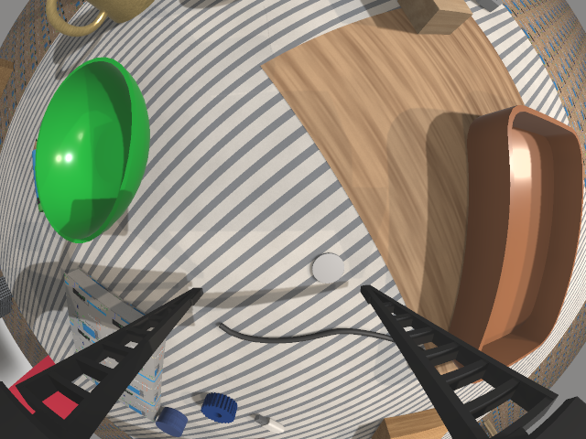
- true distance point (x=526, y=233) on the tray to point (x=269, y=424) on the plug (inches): 12.7
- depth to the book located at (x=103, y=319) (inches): 5.8
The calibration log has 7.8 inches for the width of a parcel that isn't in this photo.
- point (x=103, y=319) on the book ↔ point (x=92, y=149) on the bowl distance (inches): 6
